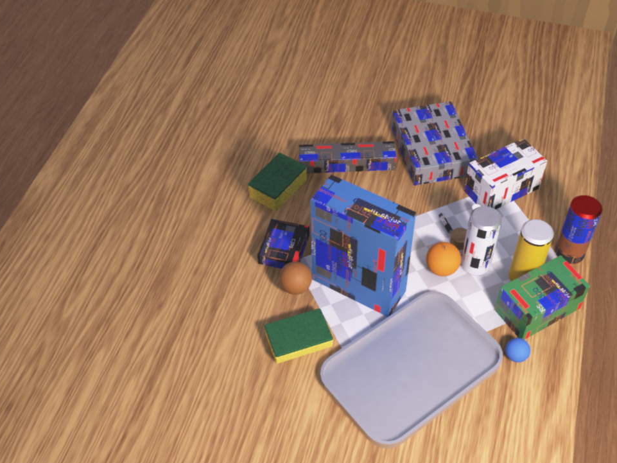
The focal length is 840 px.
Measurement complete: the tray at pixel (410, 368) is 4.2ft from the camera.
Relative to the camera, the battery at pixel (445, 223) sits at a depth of 4.8ft.
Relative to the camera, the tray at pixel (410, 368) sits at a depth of 4.2ft.
